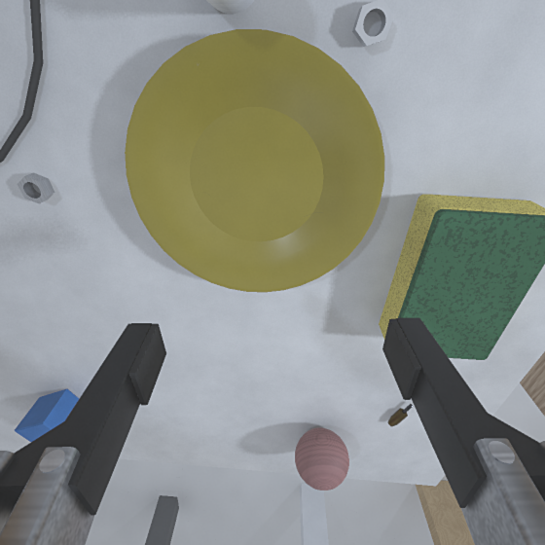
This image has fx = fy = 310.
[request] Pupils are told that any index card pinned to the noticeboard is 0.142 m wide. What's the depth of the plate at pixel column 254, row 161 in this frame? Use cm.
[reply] ~19.1 centimeters
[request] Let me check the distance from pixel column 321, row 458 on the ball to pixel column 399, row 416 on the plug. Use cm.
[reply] ~9 centimeters
